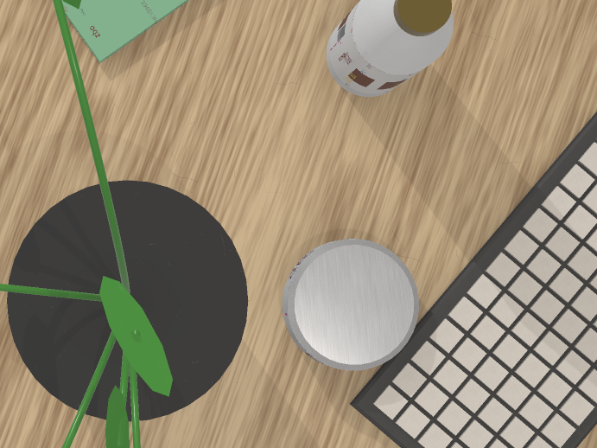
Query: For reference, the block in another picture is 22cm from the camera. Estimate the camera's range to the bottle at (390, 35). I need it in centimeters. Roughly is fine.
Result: 91
